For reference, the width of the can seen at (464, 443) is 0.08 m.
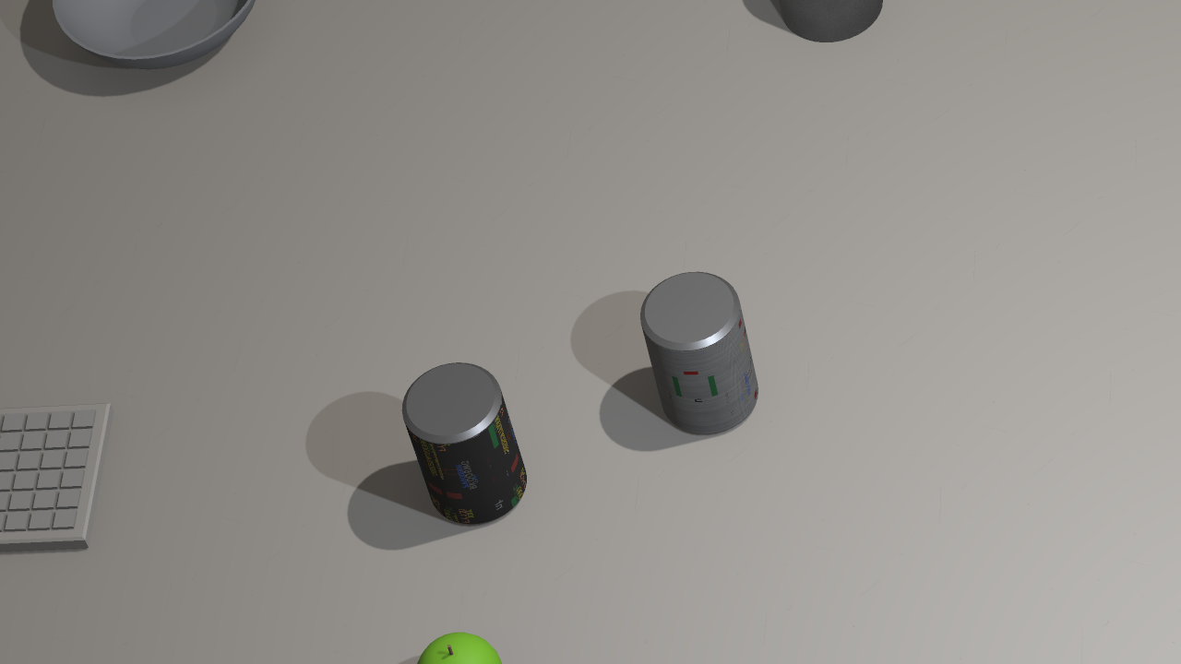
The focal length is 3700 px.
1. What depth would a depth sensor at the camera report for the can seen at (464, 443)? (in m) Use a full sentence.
The depth of the can seen at (464, 443) is 2.91 m.
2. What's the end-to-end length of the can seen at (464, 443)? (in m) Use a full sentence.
The span of the can seen at (464, 443) along its longest direction is 0.14 m.
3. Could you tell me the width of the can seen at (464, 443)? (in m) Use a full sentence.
In reality, the can seen at (464, 443) is 0.08 m wide.
